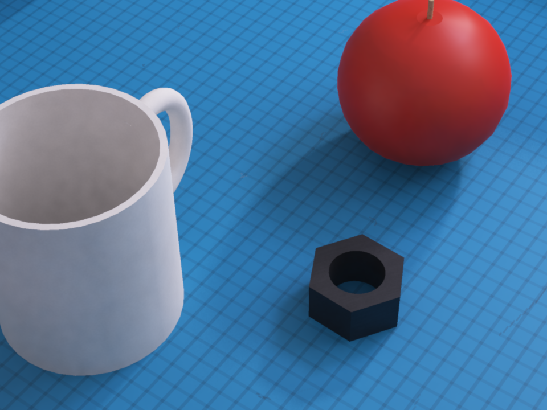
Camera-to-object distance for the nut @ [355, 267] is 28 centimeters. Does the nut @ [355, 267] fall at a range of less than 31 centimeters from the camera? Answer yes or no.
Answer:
yes
